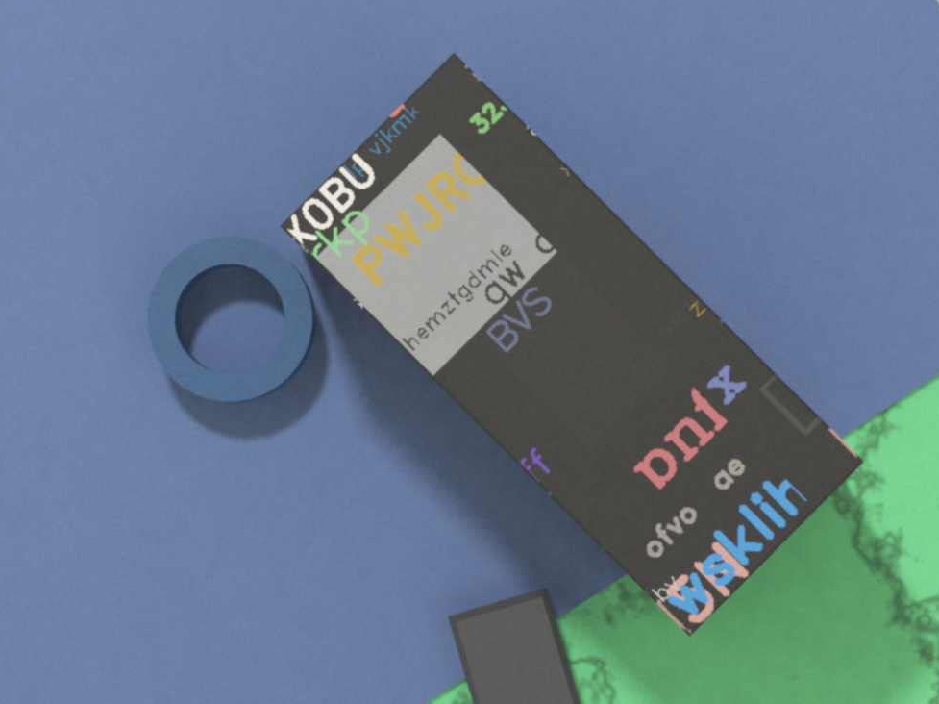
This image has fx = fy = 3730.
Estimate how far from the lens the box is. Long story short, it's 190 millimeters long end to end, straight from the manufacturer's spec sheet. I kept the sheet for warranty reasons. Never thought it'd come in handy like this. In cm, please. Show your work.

Actual span ≈ 19.0 cm (your figure)
Endpoints: (367, 139), (776, 548)
Span in the image = √((776 − 367)² + (548 − 139)²) = 578 px
Distance from the camera = focal length × actual span ÷ span in the image = 3730 × 19.0 ÷ 578 = 122.6 cm
